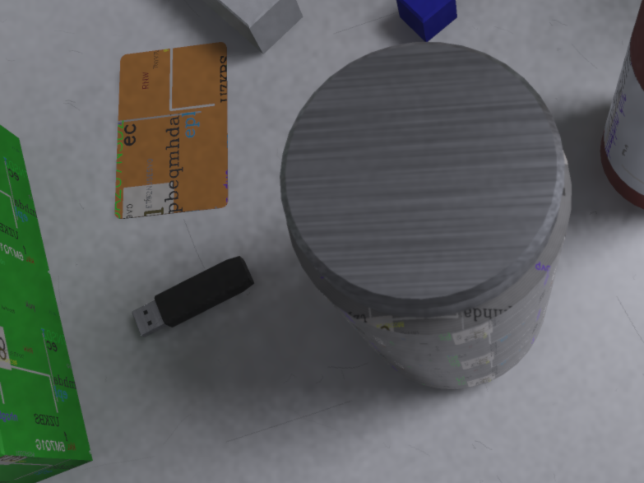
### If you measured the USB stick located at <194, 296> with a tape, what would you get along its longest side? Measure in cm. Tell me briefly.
Approximately 5.4 centimetres.

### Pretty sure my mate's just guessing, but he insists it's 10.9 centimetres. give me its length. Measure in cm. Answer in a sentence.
I make the USB stick located at <194, 296> about 5.4 centimetres.

